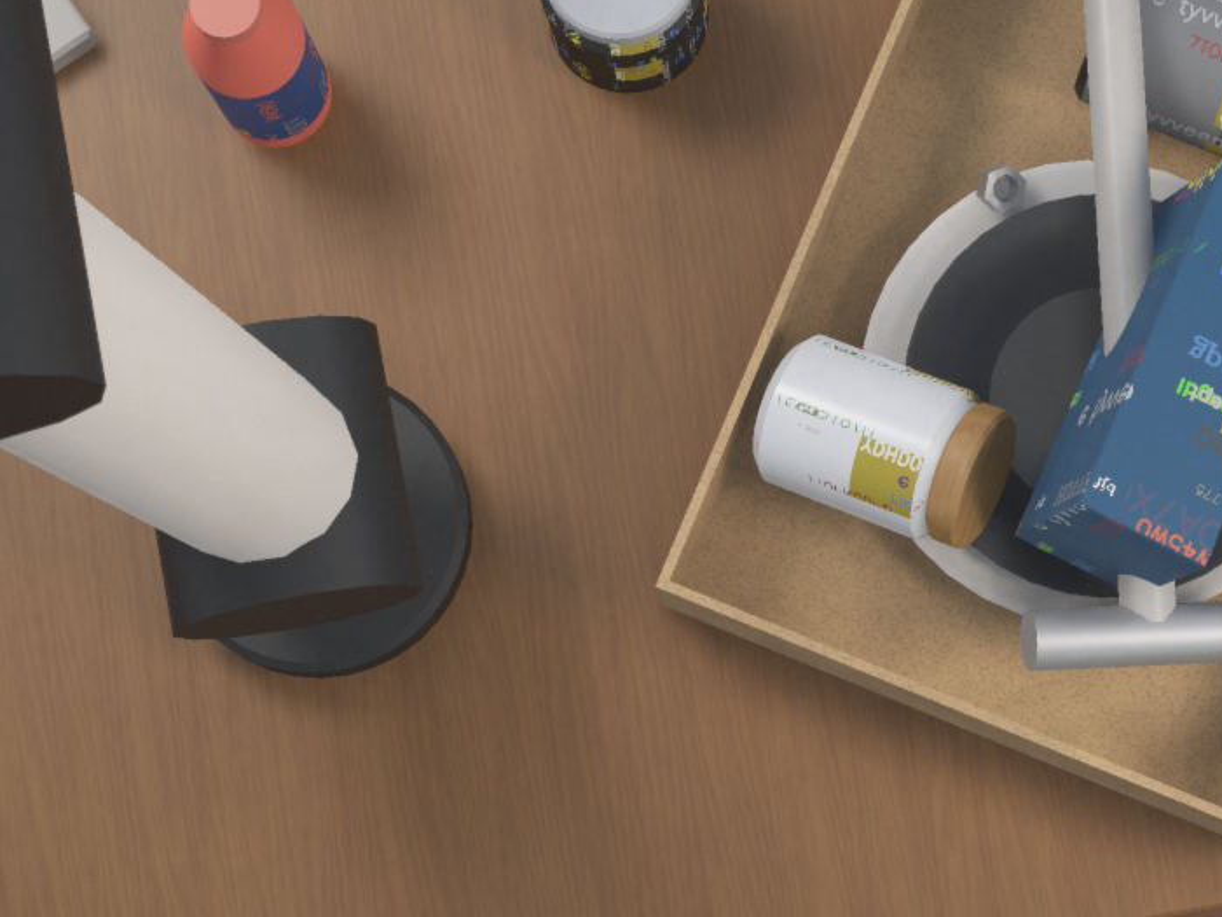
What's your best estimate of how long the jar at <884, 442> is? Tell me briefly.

Around 0.11 m long.

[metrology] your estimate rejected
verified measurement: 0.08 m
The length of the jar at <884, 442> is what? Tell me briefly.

From what you told me, 0.08 m.

